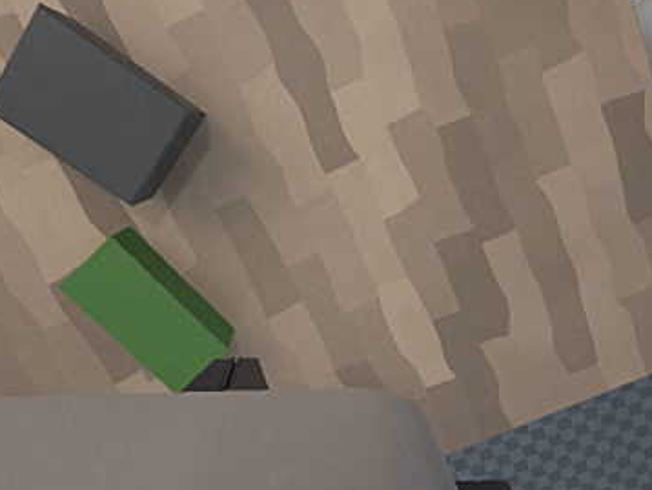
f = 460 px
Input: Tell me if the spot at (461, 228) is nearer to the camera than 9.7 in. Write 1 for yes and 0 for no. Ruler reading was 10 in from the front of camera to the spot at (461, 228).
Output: 0
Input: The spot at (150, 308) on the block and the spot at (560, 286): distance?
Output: Roughly 8.9 in
